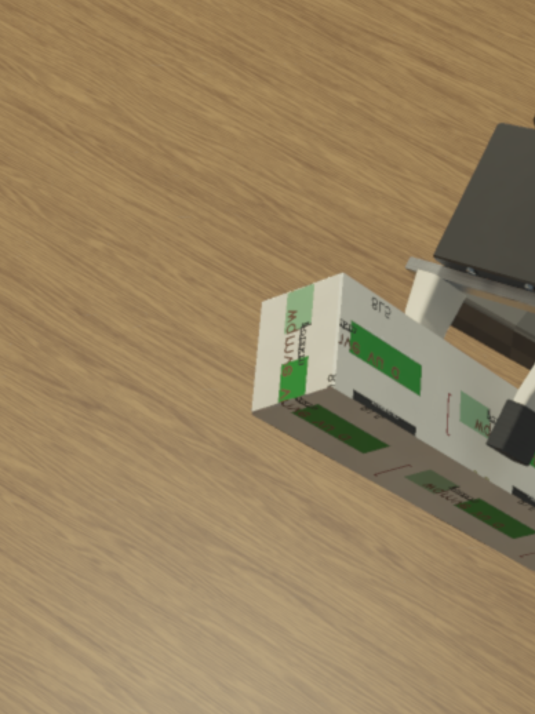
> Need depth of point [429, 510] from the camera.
About 75.2 centimetres
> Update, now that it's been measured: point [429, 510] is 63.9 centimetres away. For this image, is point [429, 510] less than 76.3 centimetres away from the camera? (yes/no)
Yes
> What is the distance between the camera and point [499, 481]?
About 61.7 centimetres
